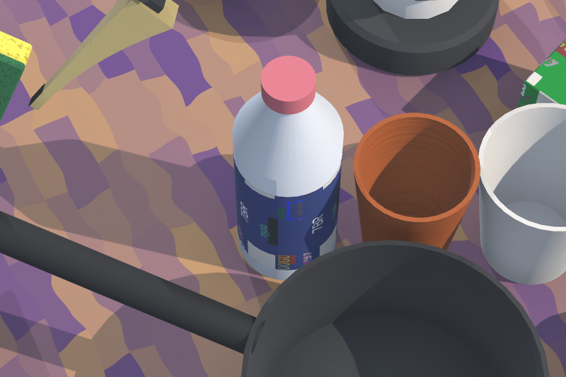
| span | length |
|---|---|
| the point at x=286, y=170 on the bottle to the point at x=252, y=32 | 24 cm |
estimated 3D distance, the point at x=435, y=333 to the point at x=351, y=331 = 5.3 cm
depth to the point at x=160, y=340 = 90.6 cm
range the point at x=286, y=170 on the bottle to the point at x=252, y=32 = 24 cm
